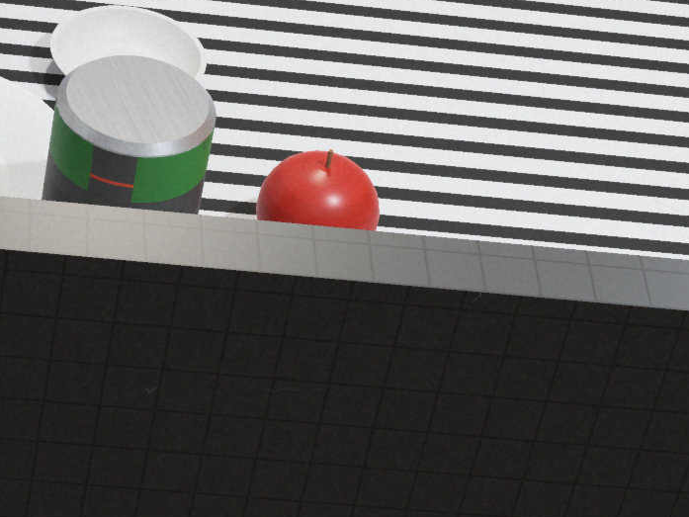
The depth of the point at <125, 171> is 1.31 meters.
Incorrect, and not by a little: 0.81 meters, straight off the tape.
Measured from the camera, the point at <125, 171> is 0.81 meters away.
